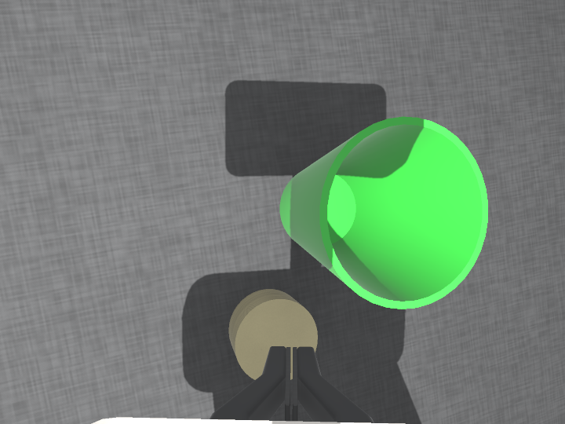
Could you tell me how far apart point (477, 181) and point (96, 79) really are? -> 19.6 centimetres.
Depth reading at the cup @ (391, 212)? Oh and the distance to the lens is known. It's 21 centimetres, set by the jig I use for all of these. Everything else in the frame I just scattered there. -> 21 centimetres.
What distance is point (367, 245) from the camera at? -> 21.5 centimetres.
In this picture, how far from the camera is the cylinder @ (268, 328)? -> 20.8 centimetres.
